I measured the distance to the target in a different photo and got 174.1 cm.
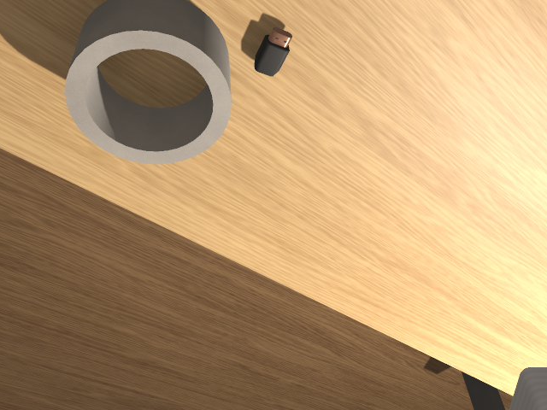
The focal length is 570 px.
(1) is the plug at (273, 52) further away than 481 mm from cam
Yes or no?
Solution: no
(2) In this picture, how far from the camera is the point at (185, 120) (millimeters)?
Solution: 395
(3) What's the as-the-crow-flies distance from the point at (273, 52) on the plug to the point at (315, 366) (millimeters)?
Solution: 2023
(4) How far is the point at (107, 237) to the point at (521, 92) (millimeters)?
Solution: 1360
